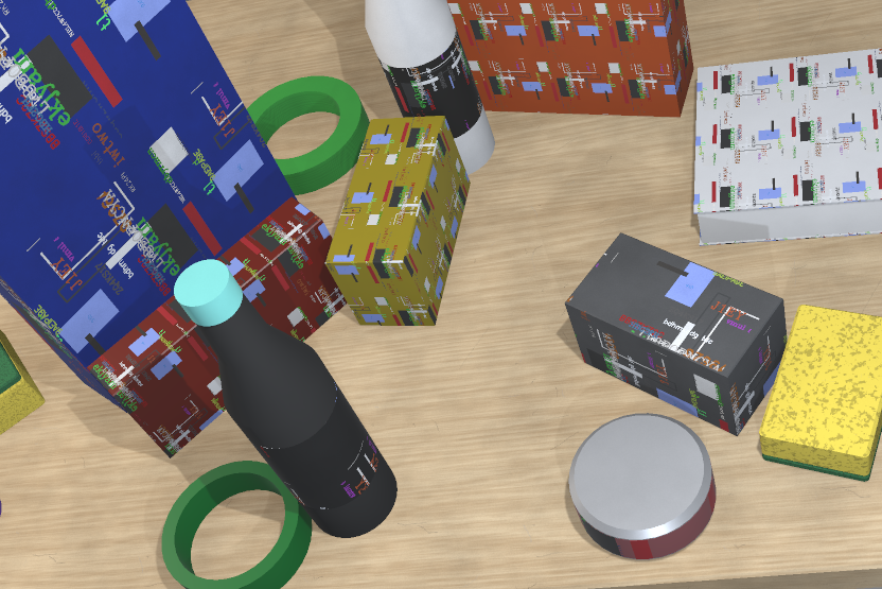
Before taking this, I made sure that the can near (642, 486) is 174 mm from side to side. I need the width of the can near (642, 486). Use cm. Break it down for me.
True span ≈ 17.4 cm (from the question)
Answer: 17.4 cm
